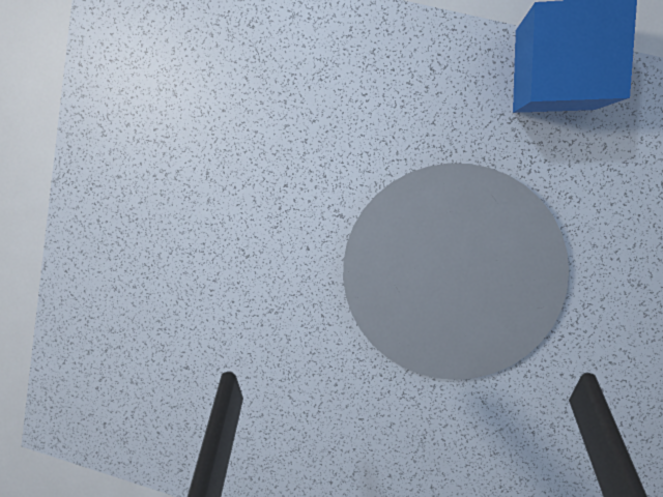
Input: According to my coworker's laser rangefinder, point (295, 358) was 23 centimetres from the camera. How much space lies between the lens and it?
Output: 23 centimetres
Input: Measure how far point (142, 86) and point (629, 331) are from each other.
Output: Roughly 25 centimetres
